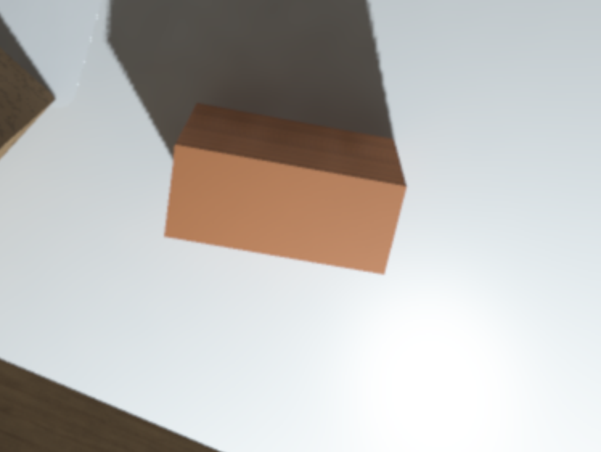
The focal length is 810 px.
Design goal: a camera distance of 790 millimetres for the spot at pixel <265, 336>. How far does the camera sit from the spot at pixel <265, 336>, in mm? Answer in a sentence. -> The camera is 385 millimetres from the spot at pixel <265, 336>.
